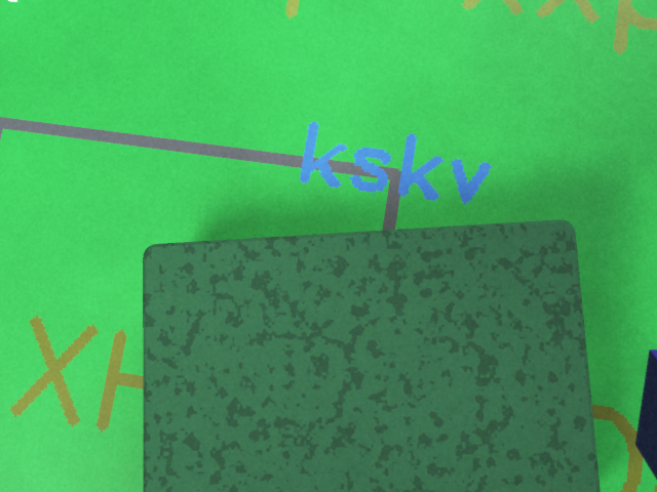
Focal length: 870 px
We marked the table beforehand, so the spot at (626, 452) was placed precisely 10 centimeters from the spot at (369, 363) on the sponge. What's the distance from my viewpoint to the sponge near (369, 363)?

28 centimeters

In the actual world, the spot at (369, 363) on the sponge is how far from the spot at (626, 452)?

10 centimeters

